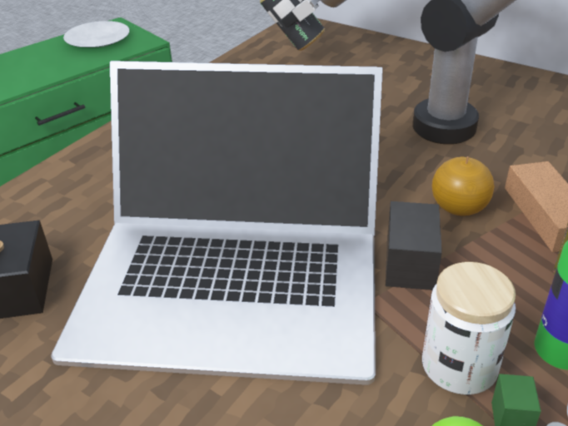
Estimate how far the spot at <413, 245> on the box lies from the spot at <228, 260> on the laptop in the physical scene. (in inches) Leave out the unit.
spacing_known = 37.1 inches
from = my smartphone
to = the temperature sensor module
9.2
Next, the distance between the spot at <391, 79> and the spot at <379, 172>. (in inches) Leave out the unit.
12.5
